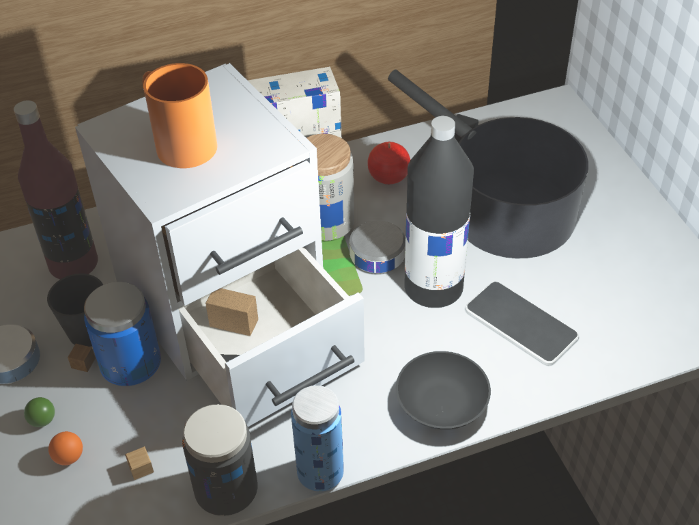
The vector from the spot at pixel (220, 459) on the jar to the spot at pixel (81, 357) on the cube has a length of 1 ft.
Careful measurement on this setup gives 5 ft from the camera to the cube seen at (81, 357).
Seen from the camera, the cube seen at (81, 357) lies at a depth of 5 ft.
